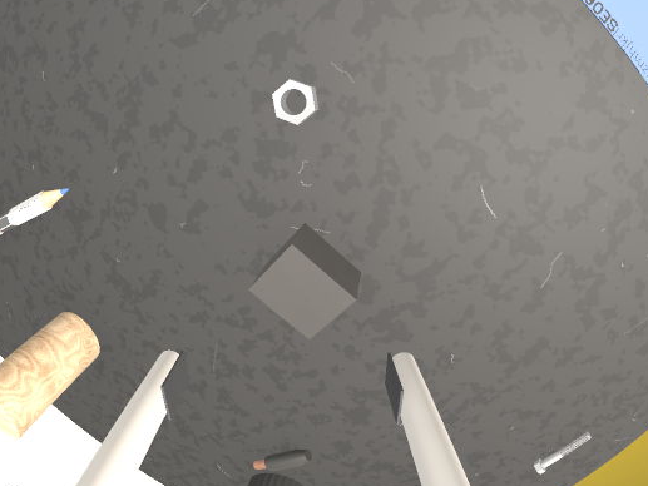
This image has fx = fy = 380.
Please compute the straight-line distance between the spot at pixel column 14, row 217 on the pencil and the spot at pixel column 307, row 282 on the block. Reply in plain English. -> Roughly 15.8 centimeters in a straight line.
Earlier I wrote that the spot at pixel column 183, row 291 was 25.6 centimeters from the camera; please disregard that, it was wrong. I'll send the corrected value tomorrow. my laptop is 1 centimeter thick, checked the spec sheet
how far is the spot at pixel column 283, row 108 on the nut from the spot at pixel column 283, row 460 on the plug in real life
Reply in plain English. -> Around 17.3 centimeters.
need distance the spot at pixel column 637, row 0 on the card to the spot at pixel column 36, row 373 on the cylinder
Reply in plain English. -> I get 29.3 centimeters.
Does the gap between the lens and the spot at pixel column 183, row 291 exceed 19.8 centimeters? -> no
